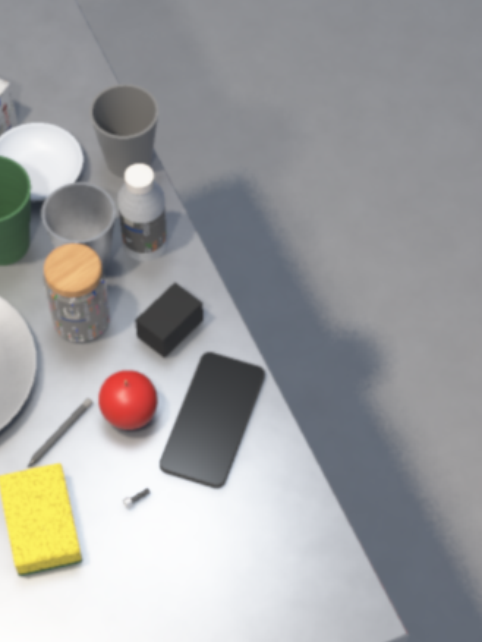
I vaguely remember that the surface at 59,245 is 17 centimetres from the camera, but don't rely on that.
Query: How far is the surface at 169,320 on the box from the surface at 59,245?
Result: Roughly 14 centimetres in a straight line.
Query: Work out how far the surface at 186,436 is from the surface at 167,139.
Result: Approximately 149 centimetres.
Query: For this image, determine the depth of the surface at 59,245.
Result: Close to 159 centimetres.
